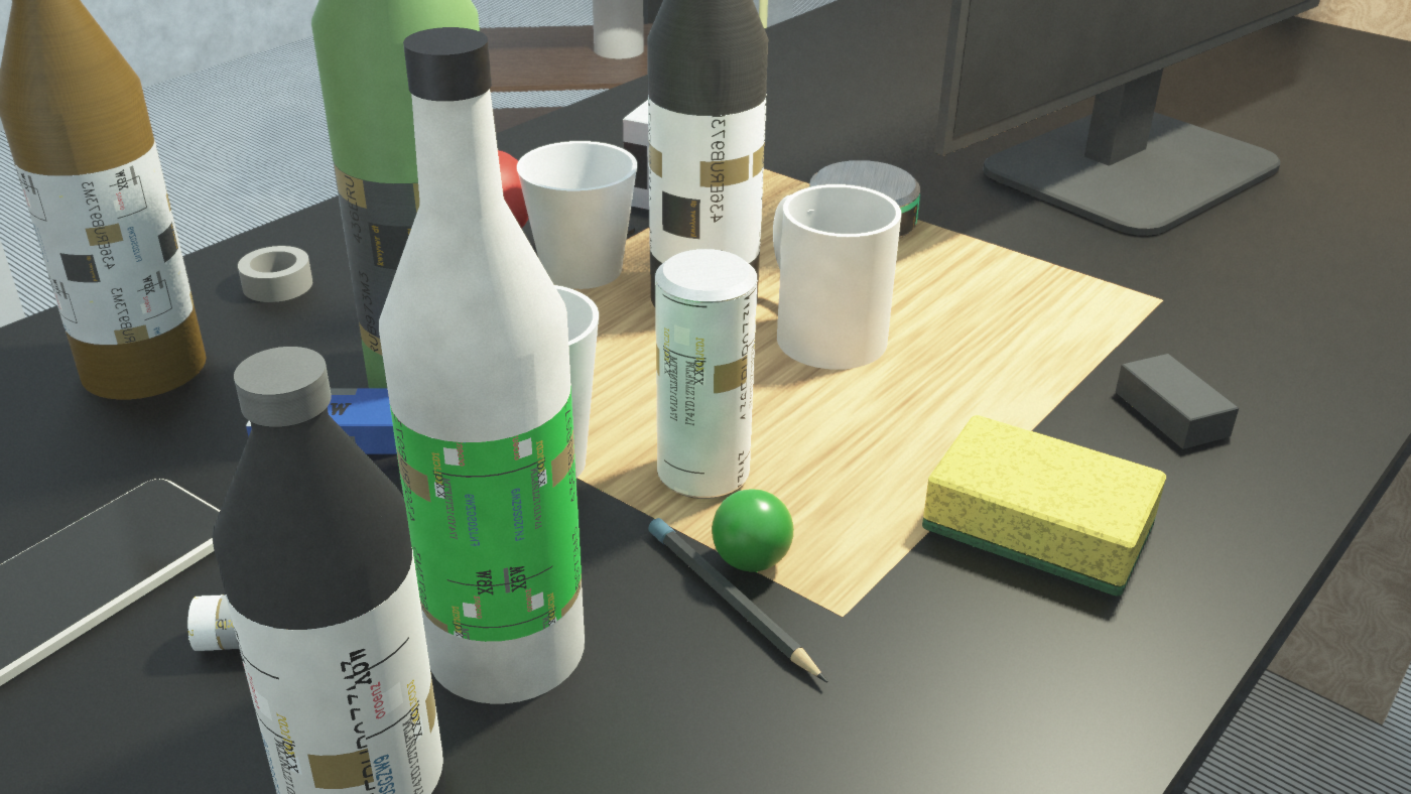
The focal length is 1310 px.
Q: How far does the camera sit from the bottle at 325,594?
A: 457 millimetres
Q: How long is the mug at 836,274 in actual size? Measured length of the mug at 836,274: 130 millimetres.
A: 130 millimetres
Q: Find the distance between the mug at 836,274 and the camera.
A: 874 millimetres
